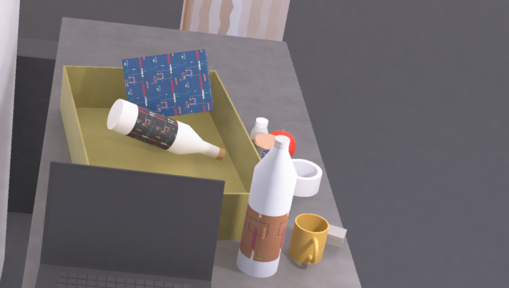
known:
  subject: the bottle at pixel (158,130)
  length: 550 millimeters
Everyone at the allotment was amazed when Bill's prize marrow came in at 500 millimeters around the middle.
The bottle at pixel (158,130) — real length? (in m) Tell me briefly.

0.55 m.

